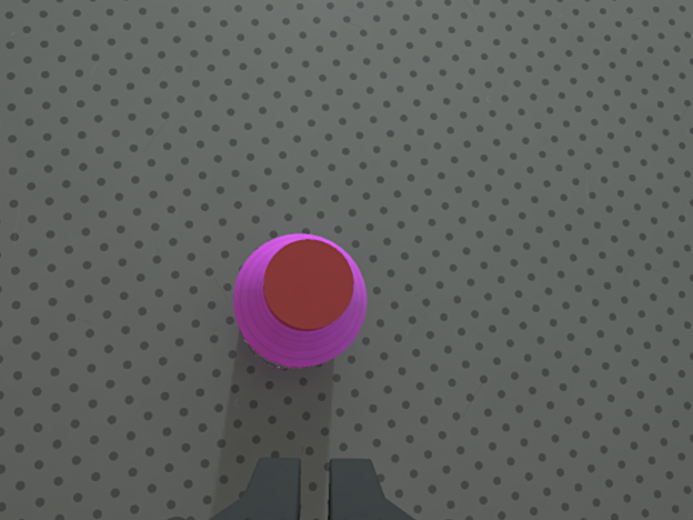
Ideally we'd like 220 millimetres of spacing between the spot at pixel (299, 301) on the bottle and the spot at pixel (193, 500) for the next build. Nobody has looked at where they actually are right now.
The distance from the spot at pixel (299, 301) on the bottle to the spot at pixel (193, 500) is 186 millimetres.
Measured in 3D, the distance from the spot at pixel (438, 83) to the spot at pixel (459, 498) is 243 millimetres.
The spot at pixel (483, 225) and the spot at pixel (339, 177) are 91 millimetres apart.
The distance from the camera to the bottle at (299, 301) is 218 millimetres.
